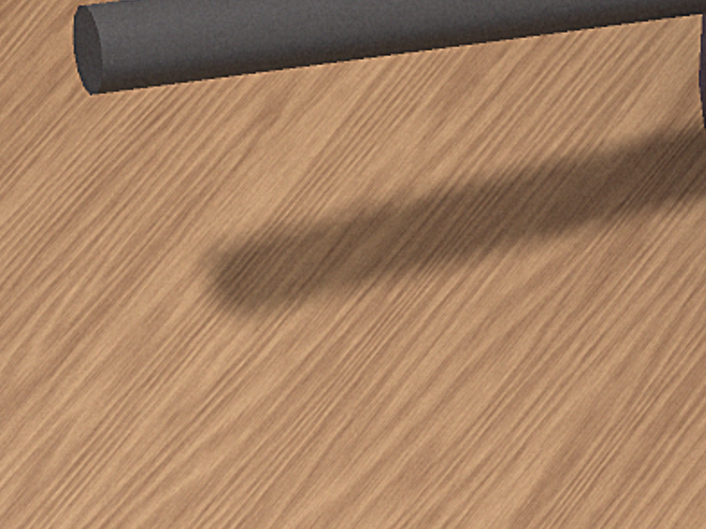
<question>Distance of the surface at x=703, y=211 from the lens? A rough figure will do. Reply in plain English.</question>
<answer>It's 1.5 m away.</answer>
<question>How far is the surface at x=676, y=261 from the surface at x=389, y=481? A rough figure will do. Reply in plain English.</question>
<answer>It comes to 0.1 m.</answer>
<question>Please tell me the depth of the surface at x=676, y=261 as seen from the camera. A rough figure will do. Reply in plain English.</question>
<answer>It's about 1.5 m away.</answer>
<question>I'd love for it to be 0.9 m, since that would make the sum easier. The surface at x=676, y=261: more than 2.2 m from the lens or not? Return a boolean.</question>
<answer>false</answer>
